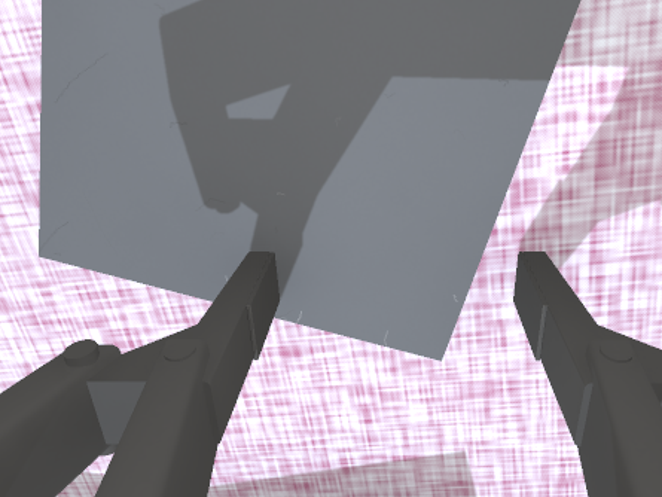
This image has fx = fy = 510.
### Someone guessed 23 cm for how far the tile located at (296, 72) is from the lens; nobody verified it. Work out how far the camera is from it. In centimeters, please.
around 10 cm

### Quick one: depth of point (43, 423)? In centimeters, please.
around 8 cm

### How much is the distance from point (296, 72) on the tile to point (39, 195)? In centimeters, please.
around 7 cm

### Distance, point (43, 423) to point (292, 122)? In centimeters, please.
around 6 cm

